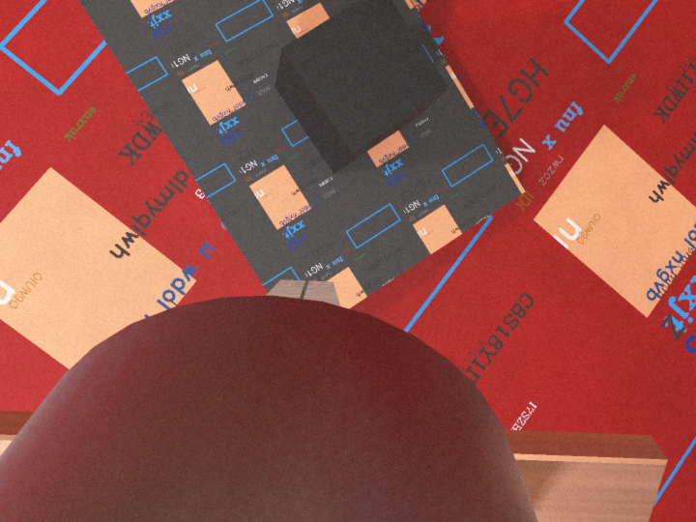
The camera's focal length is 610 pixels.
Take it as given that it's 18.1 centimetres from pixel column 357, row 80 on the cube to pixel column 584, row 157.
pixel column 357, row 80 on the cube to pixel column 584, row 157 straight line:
18.1 centimetres
